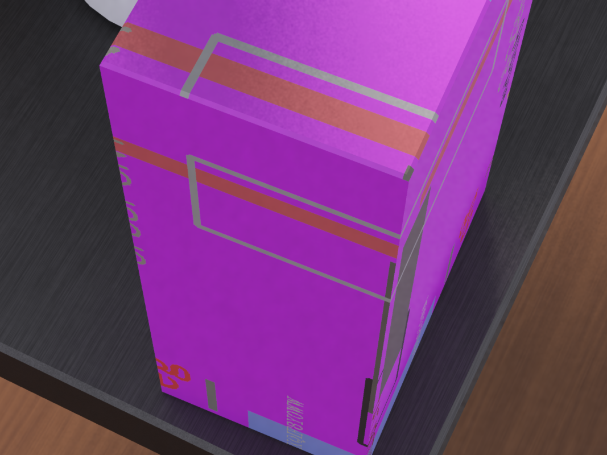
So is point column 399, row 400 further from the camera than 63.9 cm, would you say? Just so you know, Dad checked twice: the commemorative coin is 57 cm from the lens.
No

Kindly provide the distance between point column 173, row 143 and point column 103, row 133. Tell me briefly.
approx 18.3 cm

